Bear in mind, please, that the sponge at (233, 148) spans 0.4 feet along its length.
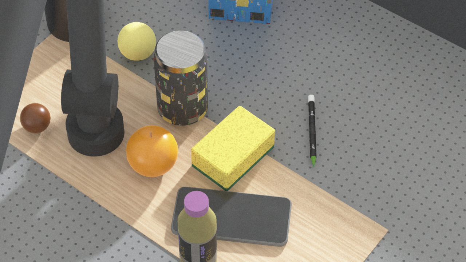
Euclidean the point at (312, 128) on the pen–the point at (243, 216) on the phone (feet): 0.6
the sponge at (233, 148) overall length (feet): 0.4
